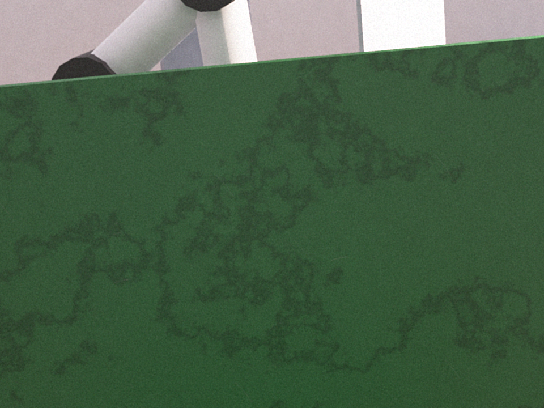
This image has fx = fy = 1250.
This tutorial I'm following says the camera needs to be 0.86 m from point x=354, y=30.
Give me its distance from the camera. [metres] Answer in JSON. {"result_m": 5.3}
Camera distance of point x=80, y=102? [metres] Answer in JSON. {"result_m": 1.34}
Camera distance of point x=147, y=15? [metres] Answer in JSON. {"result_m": 1.69}
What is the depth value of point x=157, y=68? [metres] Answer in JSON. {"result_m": 5.2}
